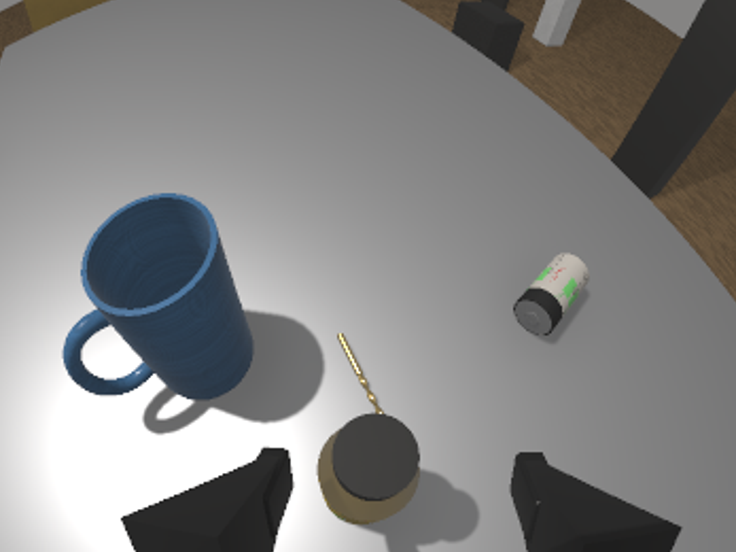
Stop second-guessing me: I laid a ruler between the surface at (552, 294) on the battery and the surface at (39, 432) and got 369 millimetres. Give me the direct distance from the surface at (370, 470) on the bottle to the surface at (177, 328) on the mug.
106 millimetres.

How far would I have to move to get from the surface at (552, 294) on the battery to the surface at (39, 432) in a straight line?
369 millimetres.

